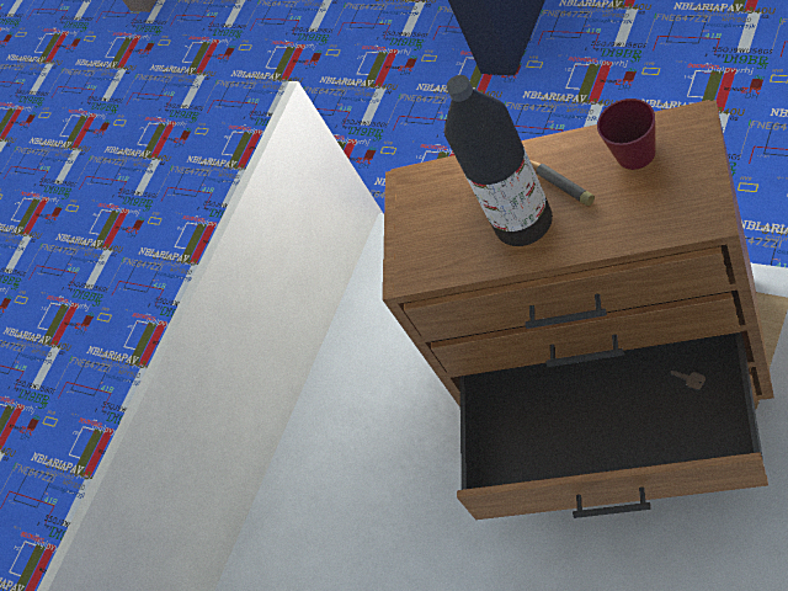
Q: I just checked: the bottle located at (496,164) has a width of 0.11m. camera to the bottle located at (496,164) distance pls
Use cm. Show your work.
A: Physical size = 11.0 cm (from the question)
Edge pixels: (464, 174), (522, 145)
Size in pixels = sqrt((522 - 464)**2 + (174 - 145)**2) = 65 px
Focal length ~ 1170 px
Depth = focal length * physical size / size in pixels = 1170 * 11.0 / 65 = 198.0 cm
